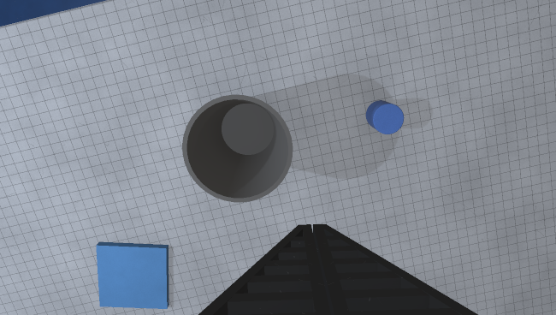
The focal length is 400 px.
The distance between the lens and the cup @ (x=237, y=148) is 0.34m.
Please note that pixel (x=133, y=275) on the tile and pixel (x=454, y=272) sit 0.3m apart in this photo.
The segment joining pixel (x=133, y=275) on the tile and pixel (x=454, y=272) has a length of 0.3m.
